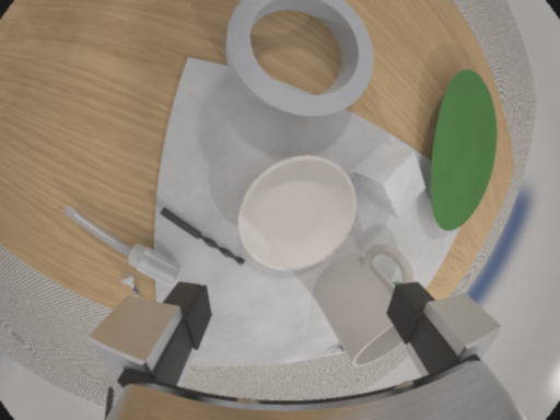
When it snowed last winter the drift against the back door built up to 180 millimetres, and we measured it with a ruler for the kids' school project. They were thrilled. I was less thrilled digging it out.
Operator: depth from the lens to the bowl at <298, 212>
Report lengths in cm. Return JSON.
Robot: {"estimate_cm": 17.2}
